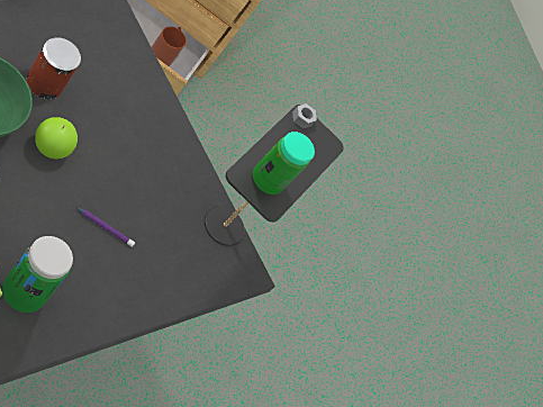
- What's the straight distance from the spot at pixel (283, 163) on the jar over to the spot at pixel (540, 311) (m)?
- 1.77 m.
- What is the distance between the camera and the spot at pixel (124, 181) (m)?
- 2.26 m.
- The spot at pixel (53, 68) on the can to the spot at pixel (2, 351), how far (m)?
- 0.55 m.
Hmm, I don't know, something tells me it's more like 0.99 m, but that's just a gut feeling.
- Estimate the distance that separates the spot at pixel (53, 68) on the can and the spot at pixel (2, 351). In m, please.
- 0.55 m.
